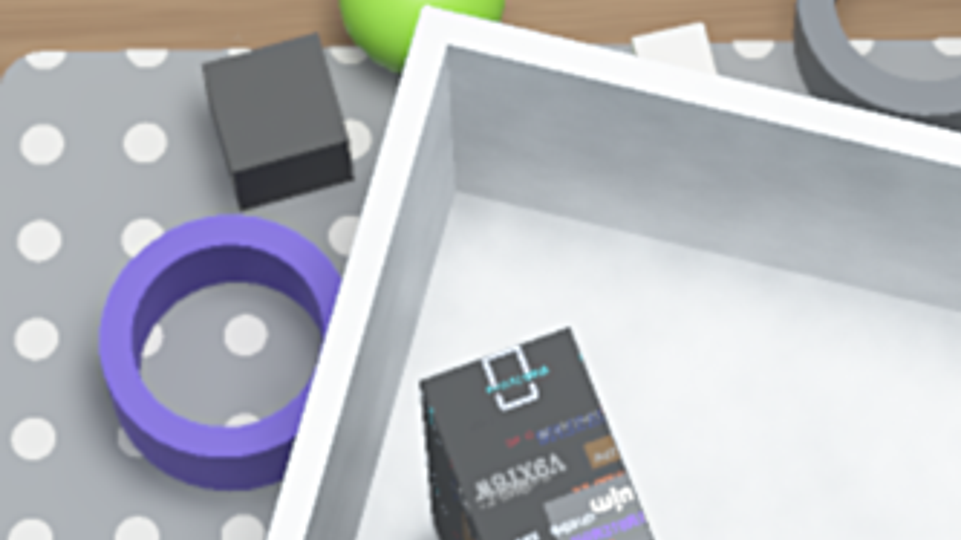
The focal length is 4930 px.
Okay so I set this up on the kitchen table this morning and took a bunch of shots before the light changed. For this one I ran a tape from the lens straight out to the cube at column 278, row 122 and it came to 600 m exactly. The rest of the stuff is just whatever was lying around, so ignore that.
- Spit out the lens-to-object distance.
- Roughly 1.99 m. The 600 m figure must have the wrong number or unit.
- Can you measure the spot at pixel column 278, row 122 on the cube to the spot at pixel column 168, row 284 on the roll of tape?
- 0.08 m.
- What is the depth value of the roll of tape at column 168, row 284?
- 1.98 m.
